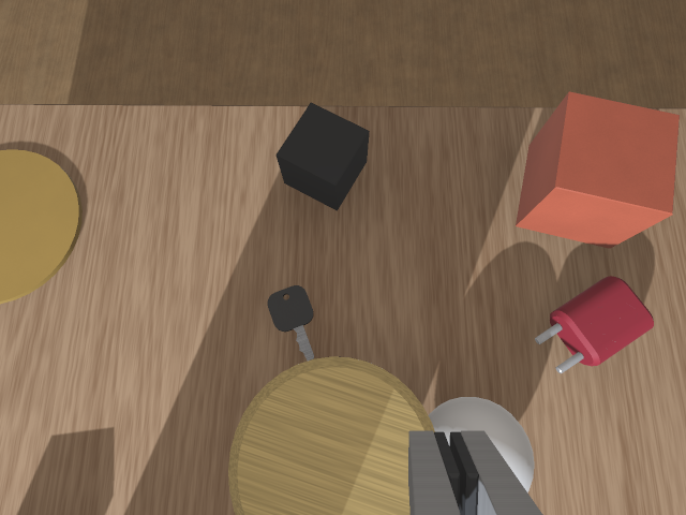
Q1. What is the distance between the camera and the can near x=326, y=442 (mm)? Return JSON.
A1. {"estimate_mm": 159}

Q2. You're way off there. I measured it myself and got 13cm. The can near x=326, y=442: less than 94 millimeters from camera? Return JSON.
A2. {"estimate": false}

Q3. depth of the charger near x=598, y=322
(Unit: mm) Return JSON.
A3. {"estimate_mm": 208}

